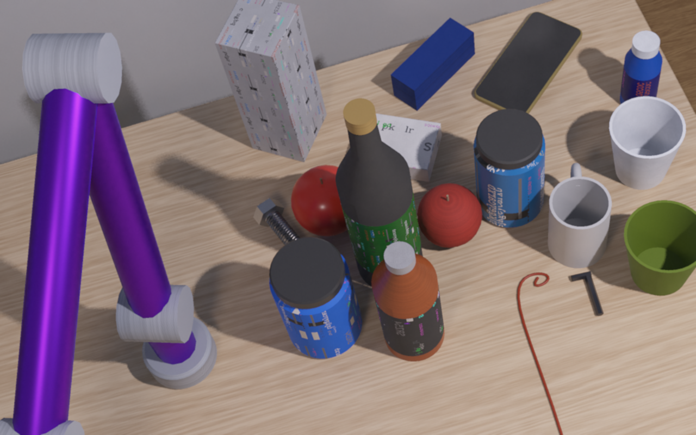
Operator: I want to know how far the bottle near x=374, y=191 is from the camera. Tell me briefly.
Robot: Its depth is about 1157 mm.
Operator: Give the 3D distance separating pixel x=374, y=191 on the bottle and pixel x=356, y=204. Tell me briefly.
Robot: Straight line: 26 mm.
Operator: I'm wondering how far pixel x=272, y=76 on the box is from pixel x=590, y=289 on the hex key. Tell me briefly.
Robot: I'd say 420 mm.
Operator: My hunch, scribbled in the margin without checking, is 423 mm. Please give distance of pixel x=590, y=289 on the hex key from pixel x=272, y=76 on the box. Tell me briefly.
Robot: They're about 420 mm apart.
